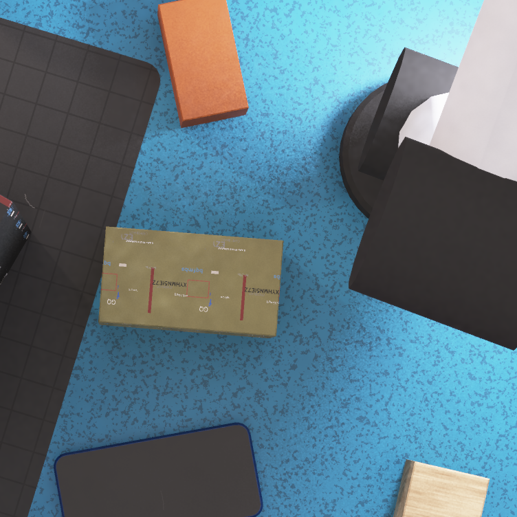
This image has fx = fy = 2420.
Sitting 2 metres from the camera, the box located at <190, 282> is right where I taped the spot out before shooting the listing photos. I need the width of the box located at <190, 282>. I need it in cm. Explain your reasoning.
Distance ≈ 200.0 cm (from the question)
Edges: (187, 331), (194, 233)
Span in the image = √((194 − 187)² + (331 − 233)²) = 98 px
Actual span = distance × span in the image ÷ focal length = 200.0 × 98 ÷ 2420 = 8.1 cm
